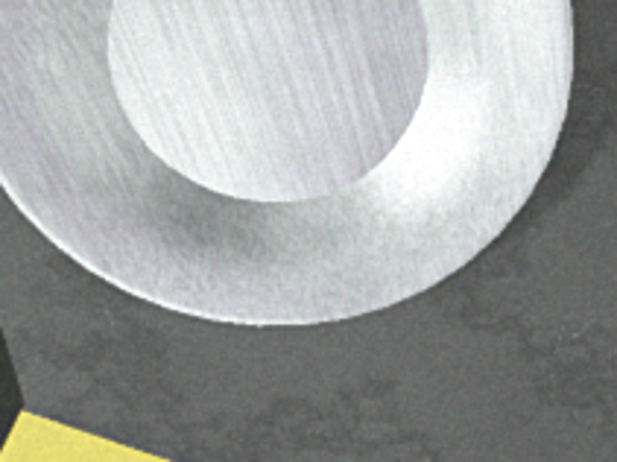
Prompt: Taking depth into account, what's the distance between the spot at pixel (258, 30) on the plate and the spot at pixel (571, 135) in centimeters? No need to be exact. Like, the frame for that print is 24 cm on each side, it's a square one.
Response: 10 cm

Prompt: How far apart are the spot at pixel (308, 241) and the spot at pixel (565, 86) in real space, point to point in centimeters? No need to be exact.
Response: 9 cm

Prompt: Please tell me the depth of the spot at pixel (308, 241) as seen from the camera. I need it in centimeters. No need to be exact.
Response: 23 cm

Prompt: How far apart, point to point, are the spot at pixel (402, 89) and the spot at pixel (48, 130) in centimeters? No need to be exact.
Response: 10 cm

